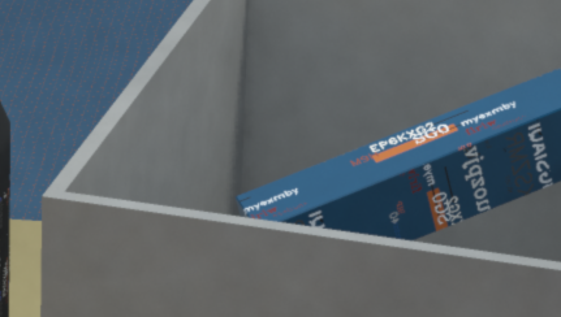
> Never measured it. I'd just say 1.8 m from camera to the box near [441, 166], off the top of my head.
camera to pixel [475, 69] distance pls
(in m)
2.25 m
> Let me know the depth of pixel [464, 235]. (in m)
2.29 m
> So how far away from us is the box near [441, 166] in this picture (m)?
2.05 m
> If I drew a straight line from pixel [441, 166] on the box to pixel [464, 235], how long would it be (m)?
0.25 m
